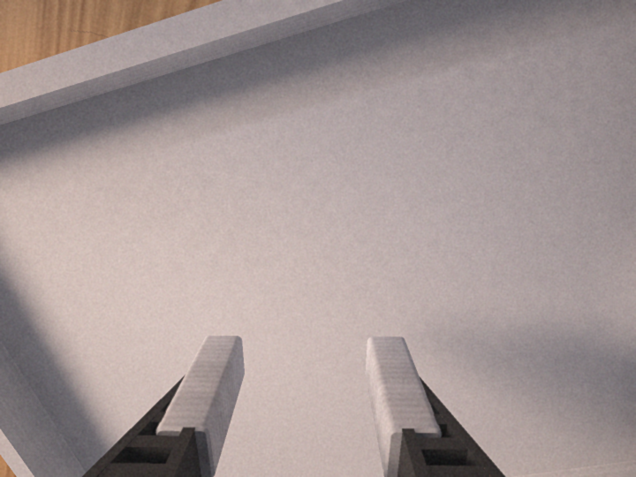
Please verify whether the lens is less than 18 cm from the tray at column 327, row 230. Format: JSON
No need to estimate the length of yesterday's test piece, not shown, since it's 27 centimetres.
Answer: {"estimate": true}
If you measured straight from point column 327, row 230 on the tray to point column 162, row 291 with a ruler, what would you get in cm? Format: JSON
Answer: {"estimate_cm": 7}
